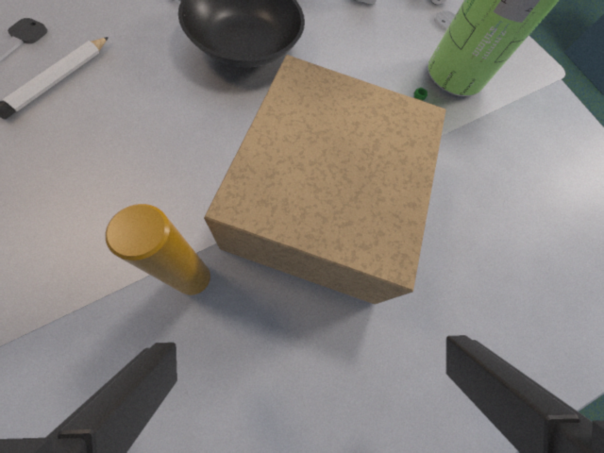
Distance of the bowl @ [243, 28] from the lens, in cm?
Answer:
Estimated at 25.1 cm.
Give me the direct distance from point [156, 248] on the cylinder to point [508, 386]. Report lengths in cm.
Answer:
Close to 11.1 cm.
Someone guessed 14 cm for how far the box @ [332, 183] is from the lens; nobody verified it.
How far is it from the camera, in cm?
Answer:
Approximately 15 cm.
